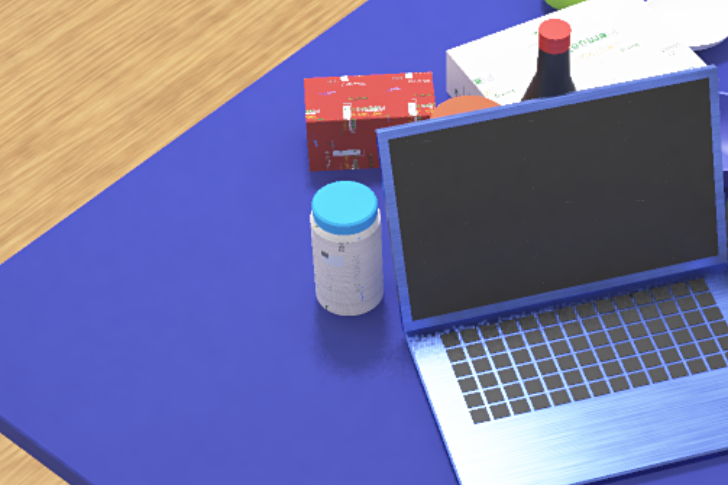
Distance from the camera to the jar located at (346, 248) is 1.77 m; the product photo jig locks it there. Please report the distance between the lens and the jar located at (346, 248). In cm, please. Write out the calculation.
Depth = 177.0 cm (given)
Answer: 177.0 cm
